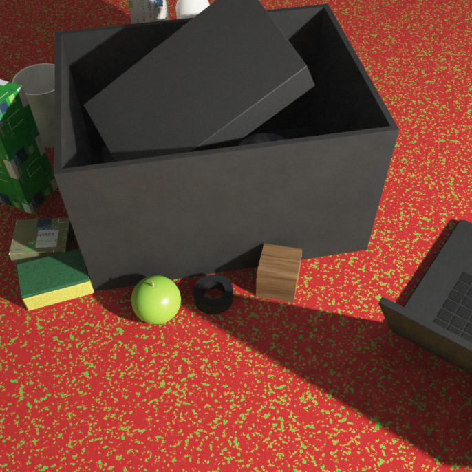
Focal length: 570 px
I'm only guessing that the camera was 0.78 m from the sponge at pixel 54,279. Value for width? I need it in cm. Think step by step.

Distance from the camera ≈ 77.4 cm
Edges: (19, 288), (86, 271)
Apparent span = √((86 − 19)² + (288 − 271)²) = 69 px
True span = distance from the camera × apparent span ÷ focal length = 77.4 × 69 ÷ 570 = 9.4 cm
